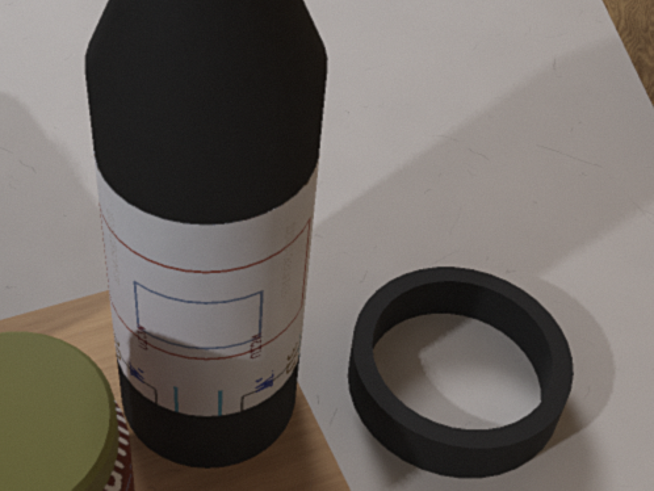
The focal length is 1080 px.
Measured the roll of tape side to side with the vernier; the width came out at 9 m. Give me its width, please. About 9cm, going by the photo. Is 9 m a typo?
